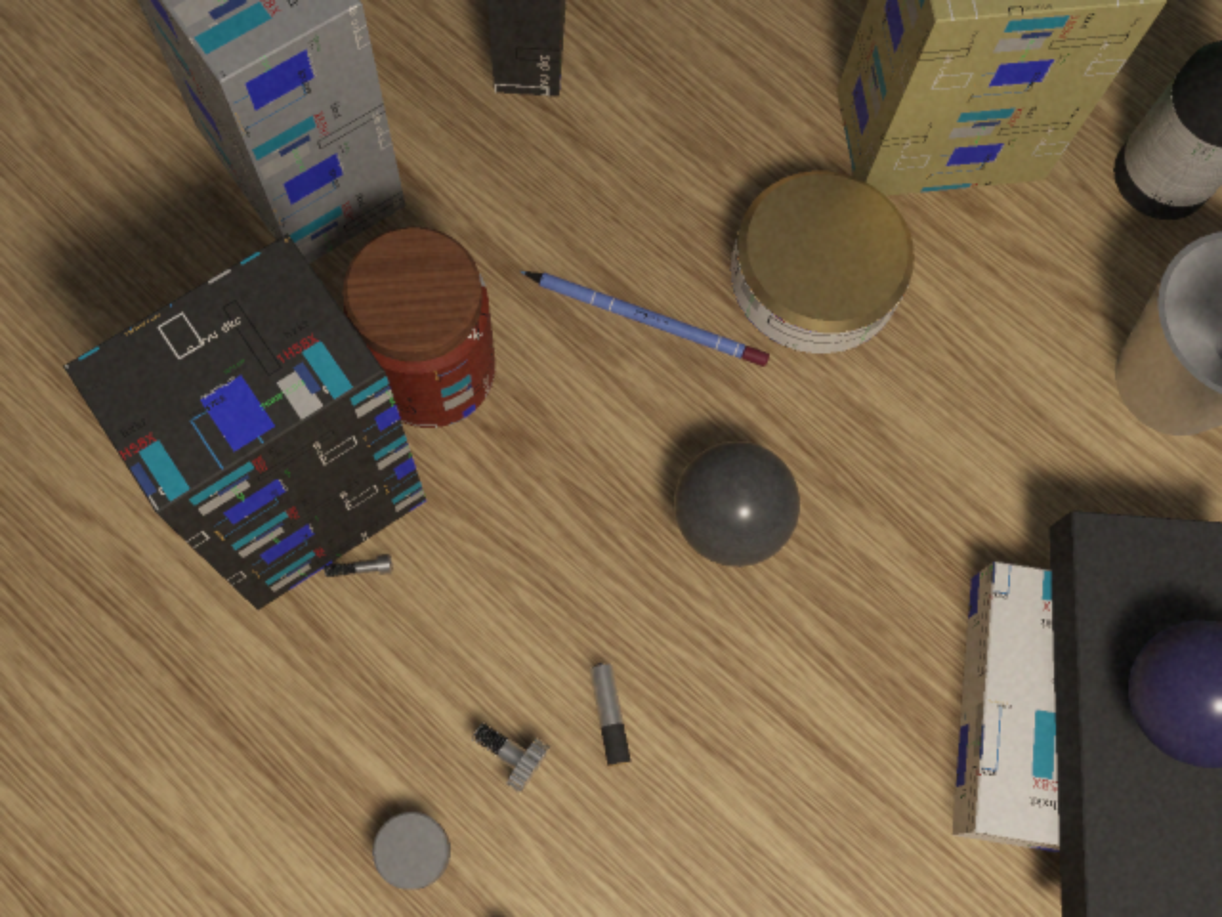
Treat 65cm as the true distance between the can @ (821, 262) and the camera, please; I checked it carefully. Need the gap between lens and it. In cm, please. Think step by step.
Depth = 65.0 cm (your figure)
Answer: 65.0 cm
